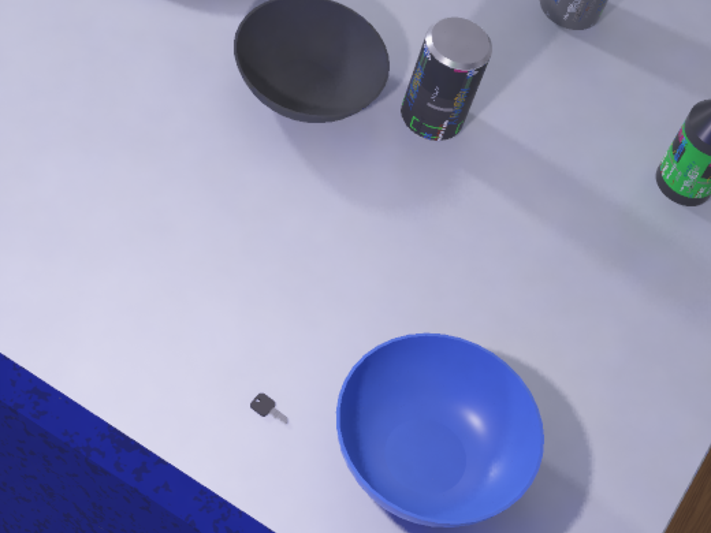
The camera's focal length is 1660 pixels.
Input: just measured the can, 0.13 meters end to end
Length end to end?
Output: 0.13 meters.
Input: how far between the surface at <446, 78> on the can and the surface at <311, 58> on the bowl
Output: 0.17 meters.
